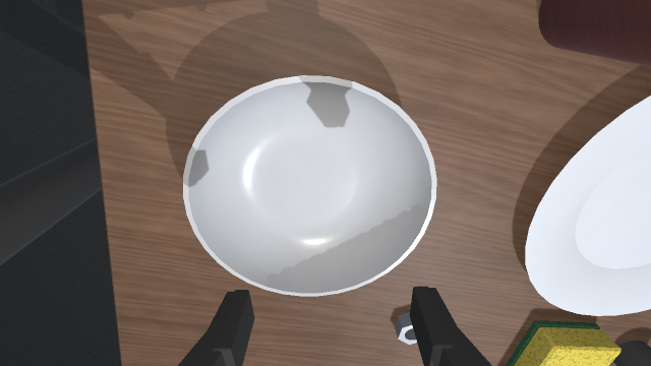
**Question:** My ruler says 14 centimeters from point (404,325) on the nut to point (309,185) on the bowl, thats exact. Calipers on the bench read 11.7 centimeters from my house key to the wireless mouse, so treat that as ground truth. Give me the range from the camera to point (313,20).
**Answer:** 14.1 centimeters

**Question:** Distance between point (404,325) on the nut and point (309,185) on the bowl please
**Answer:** 14 centimeters

